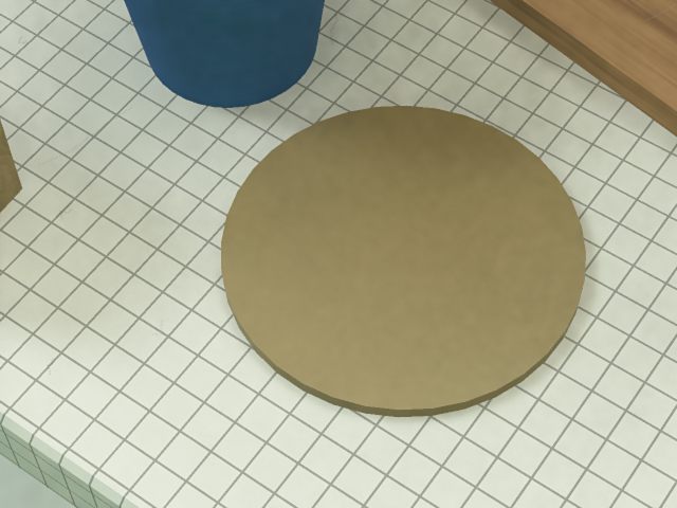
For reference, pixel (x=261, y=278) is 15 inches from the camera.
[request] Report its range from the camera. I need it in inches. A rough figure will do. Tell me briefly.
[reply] 15 inches, as you mentioned.
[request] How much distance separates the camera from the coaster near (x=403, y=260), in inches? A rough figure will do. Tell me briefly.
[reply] 15 inches.
